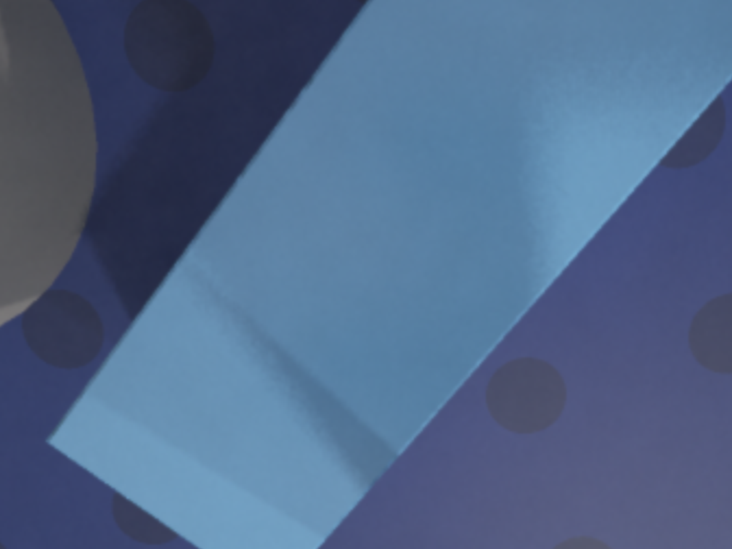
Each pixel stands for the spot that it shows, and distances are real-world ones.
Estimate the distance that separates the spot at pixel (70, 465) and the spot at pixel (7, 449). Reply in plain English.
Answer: Looks like 0.5 in.
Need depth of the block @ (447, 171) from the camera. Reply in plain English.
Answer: 3.7 in.
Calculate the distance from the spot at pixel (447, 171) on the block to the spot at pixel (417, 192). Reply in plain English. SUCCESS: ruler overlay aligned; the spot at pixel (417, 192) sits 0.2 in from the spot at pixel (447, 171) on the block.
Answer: Straight line: 0.2 in.
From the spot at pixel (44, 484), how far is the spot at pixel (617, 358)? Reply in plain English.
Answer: I get 5 in.
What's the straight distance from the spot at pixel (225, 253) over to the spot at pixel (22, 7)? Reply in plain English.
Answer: Straight line: 2.4 in.
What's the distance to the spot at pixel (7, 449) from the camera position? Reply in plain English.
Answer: Depth: 6.3 in.
